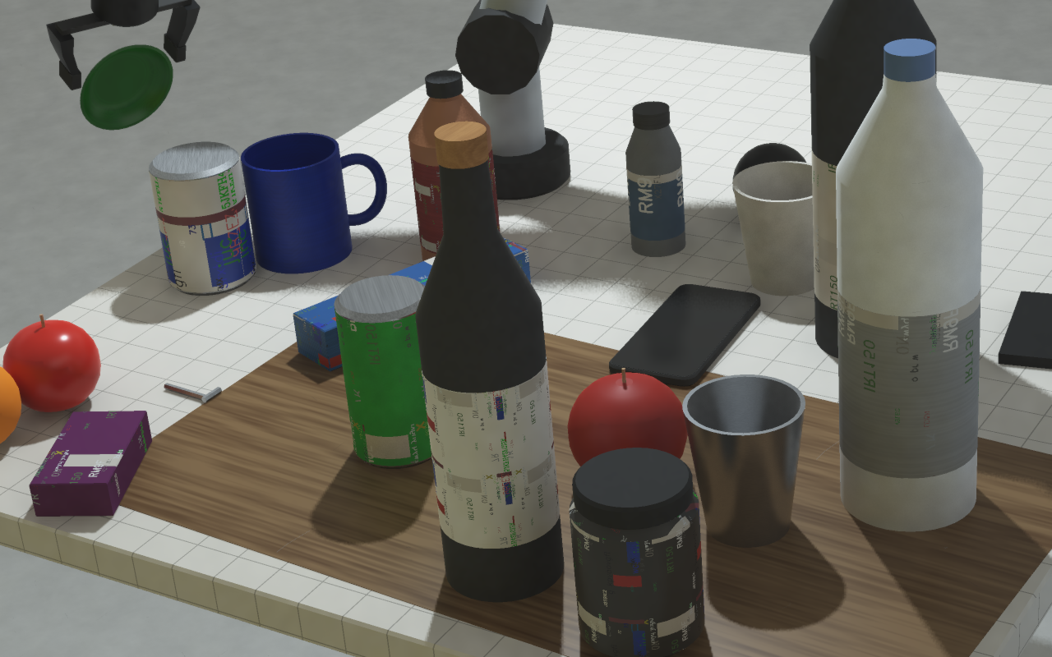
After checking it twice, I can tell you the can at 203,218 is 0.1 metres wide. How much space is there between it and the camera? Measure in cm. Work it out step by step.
Physical size = 10.0 cm (given)
Opposite edges: (159, 226), (248, 211)
Size in pixels = sqrt((248 - 159)^2 + (226 - 211)^2) = 90 px
Focal length ≈ 2100 px
Distance from the camera = focal length * physical size / size in pixels = 2100 * 10.0 / 90 = 233.3 cm
